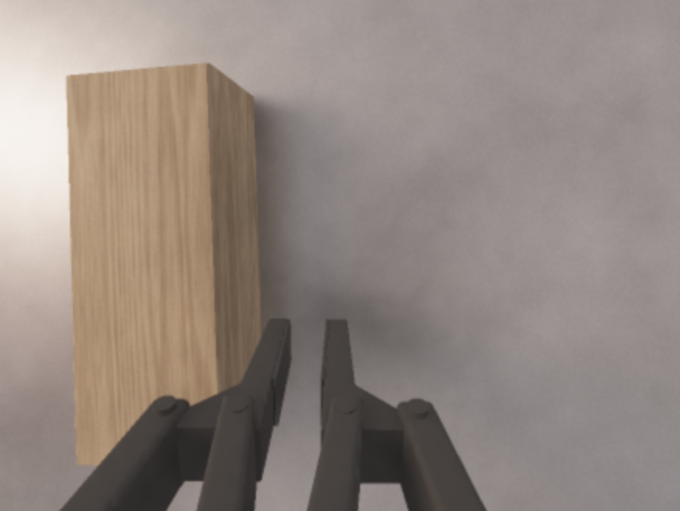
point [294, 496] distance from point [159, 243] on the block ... 10.5 cm
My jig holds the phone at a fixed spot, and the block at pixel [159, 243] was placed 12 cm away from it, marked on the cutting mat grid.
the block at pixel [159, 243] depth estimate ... 12 cm
